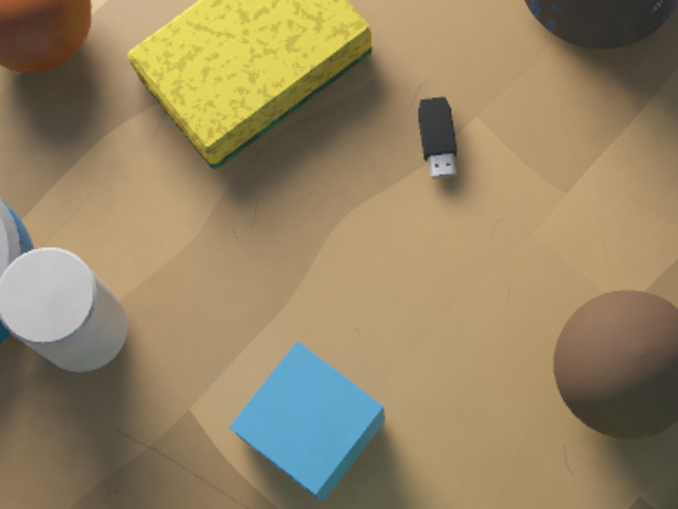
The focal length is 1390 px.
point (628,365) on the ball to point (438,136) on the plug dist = 146 millimeters
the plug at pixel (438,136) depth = 632 millimeters
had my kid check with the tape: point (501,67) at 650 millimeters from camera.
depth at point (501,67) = 650 millimeters
